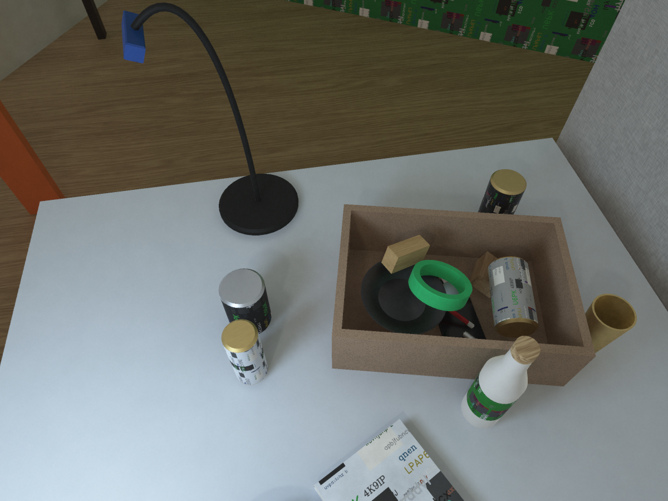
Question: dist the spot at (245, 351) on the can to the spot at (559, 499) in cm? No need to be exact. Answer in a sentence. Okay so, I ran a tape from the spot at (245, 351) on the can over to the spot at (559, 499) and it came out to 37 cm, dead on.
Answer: From the spot at (245, 351) on the can to the spot at (559, 499) it is 37 cm.

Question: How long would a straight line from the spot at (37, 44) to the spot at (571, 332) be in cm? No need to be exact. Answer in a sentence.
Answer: From the spot at (37, 44) to the spot at (571, 332) it is 237 cm.

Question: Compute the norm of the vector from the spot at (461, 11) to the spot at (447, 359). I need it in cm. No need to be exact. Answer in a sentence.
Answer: The 3D distance between the spot at (461, 11) and the spot at (447, 359) comes to 196 cm.

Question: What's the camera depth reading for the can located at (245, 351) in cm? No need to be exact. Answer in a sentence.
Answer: The can located at (245, 351) sits 51 cm from the camera.

